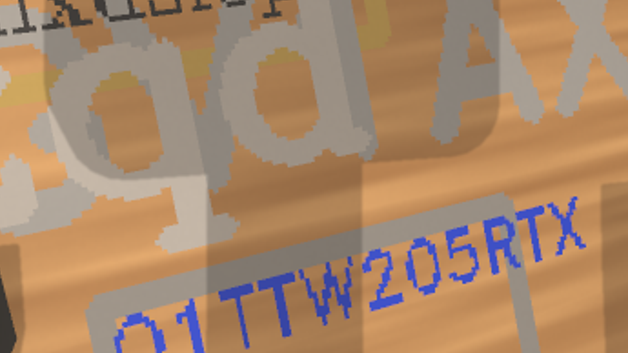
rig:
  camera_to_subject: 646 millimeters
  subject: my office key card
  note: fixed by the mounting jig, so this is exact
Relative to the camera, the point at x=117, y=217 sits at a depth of 116 millimeters.
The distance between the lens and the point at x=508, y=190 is 141 millimeters.
